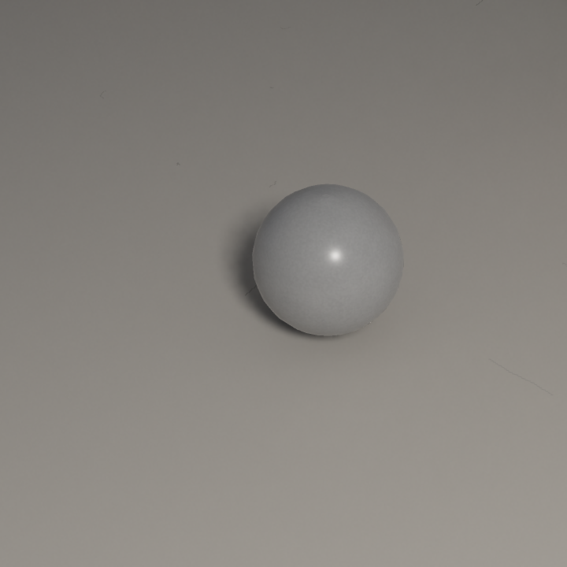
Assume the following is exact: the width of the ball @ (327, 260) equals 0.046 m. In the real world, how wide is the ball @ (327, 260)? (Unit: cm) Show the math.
True size ≈ 4.6 cm (from the question)
There's nothing to calculate: the width is 4.6 cm.
